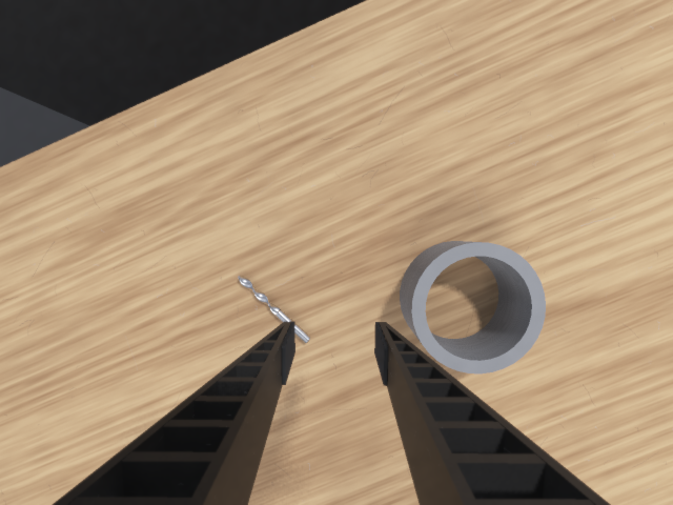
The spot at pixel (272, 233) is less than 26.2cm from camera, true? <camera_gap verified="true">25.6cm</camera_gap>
Yes.
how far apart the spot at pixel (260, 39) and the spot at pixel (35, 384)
69.2cm.
